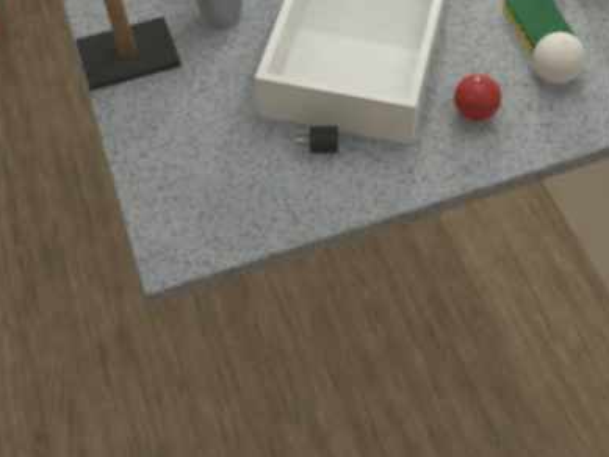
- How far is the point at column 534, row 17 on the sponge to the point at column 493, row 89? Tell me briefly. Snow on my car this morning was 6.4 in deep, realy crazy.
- Straight line: 6.7 in.
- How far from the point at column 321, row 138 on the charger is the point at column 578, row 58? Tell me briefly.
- roughly 13.6 in
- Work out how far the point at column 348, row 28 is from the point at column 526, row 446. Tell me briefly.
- Approximately 40.5 in.
